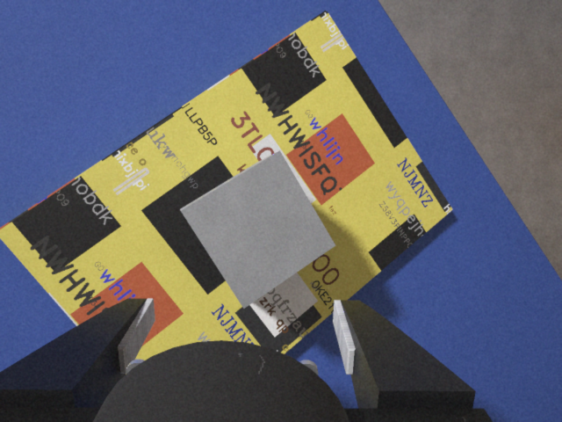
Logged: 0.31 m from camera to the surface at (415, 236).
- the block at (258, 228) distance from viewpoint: 0.217 m
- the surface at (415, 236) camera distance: 0.31 m
